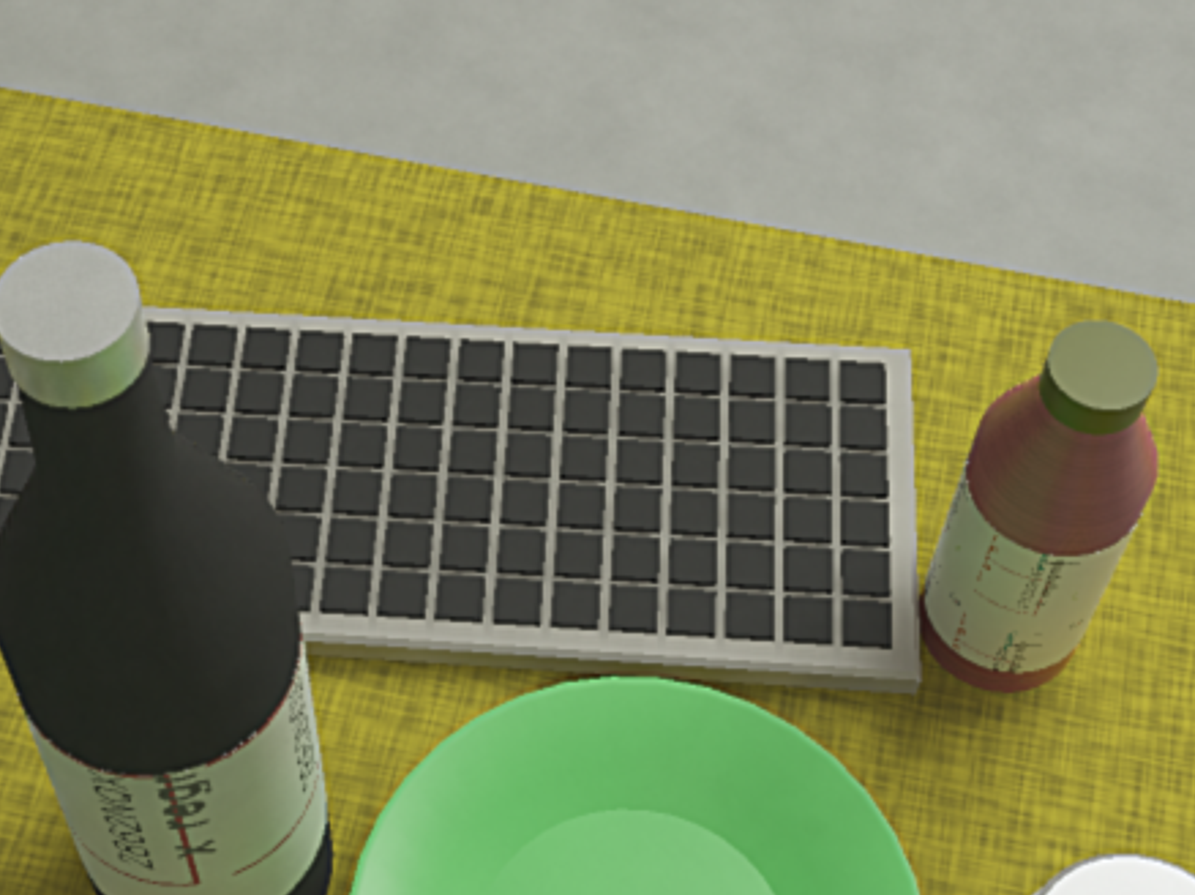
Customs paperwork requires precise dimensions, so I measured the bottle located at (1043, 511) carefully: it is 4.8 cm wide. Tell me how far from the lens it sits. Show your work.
Actual span = 4.8 cm, as given
Edge pixels: (960, 474), (1130, 535)
Apparent span = √((1130 - 960)² + (535 - 474)²) = 181 px
Focal length ≈ 2290 px
Distance = focal length · actual span / apparent span = 2290 · 4.8 / 181 = 60.7 cm
